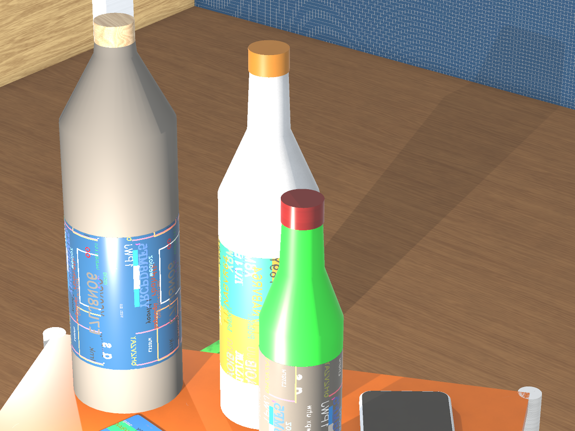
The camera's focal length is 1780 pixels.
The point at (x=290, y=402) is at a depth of 1.26 metres.
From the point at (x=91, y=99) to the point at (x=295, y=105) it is 3.76 metres.
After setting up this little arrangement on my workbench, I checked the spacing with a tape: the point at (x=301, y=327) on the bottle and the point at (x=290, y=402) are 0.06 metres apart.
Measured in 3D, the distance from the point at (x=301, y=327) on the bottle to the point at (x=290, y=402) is 0.06 metres.
